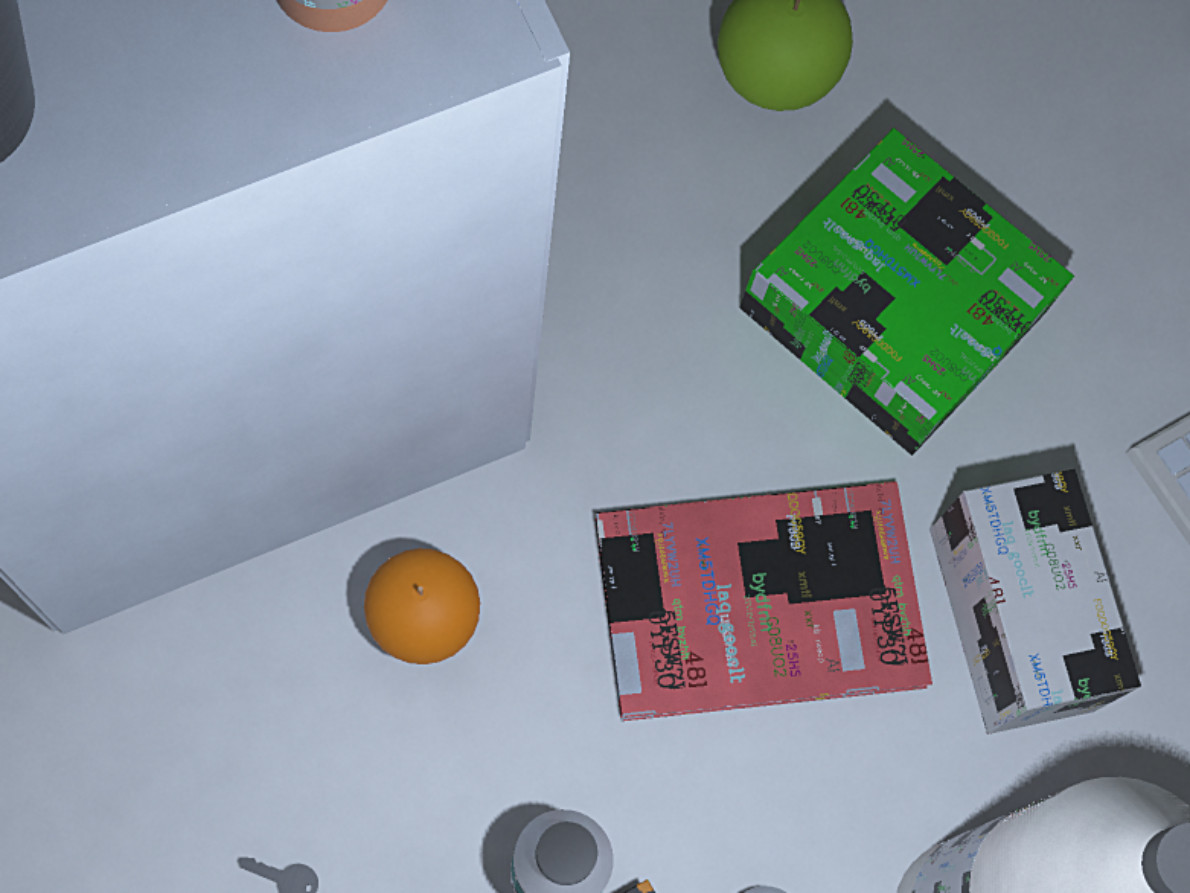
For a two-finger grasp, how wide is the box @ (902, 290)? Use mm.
134 millimetres
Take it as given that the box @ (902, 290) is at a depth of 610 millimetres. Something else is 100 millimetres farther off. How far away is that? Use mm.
710 millimetres
